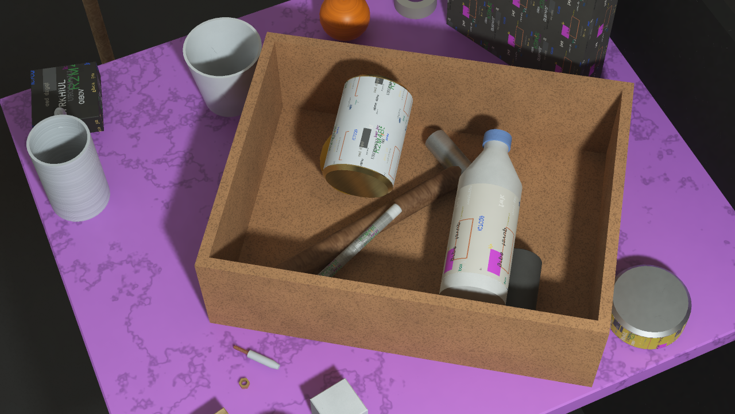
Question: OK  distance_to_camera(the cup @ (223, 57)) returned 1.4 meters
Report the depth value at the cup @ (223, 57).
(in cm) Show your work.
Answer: Depth ≈ 140.0 cm, as given
There's nothing to calculate: the depth is 140.0 cm.
